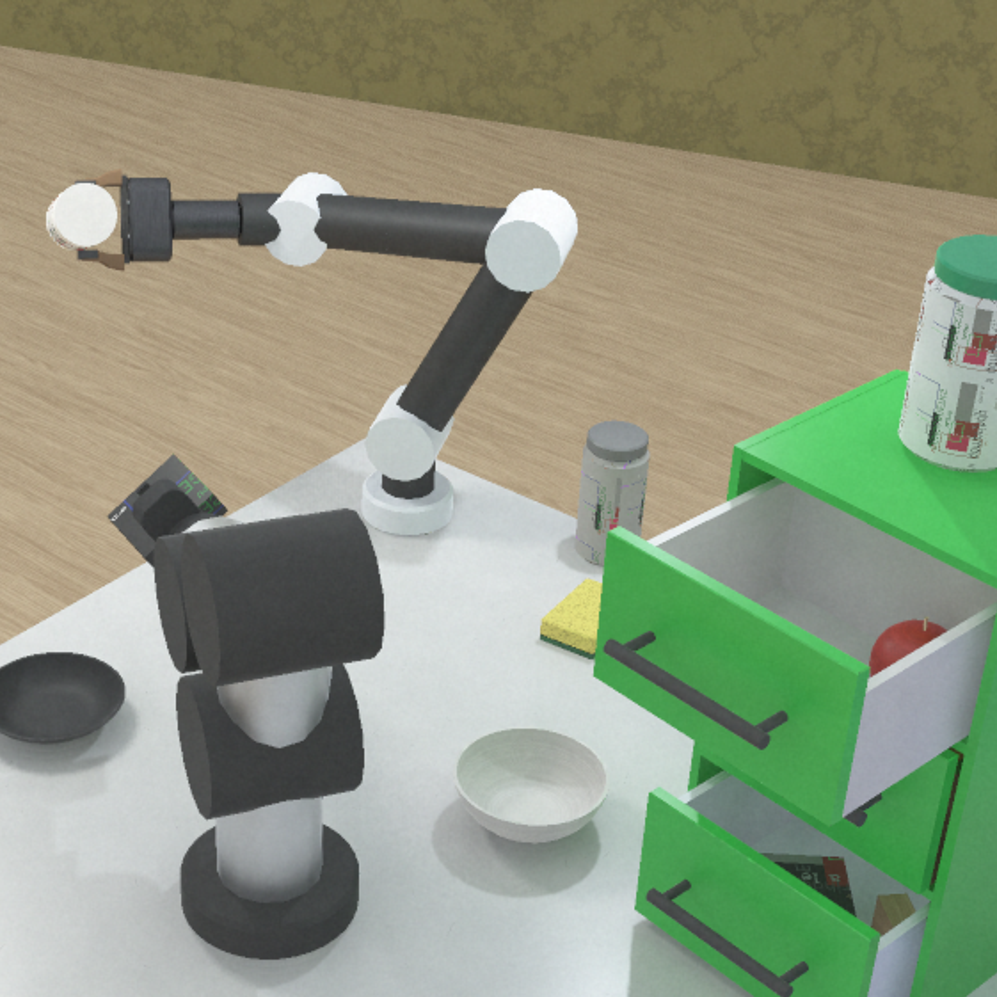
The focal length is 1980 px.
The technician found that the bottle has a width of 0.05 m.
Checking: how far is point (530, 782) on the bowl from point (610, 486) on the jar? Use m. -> 0.28 m
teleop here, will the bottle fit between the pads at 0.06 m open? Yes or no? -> yes
